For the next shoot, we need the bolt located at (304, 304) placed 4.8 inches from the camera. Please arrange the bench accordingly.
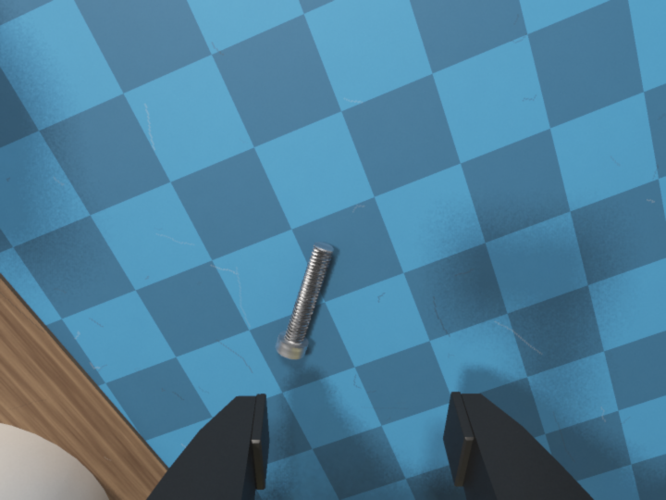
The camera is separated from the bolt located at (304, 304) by 6 inches.
